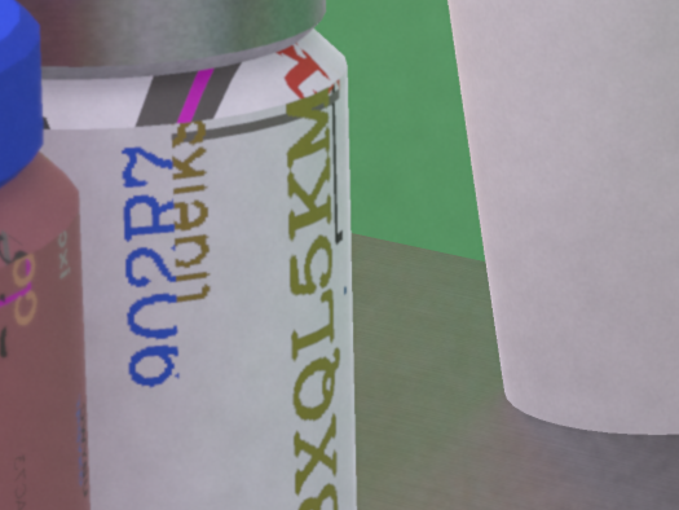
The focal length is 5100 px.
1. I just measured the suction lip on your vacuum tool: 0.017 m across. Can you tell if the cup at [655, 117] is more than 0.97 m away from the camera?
No
